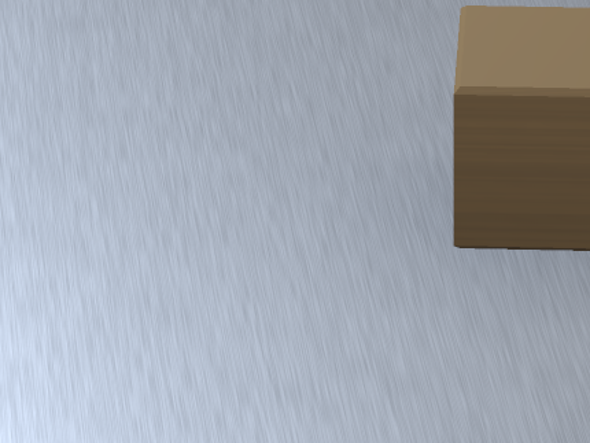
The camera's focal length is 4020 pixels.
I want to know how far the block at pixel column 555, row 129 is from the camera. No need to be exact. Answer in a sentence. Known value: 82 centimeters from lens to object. The distance from the camera to the block at pixel column 555, row 129 is 82 centimeters.
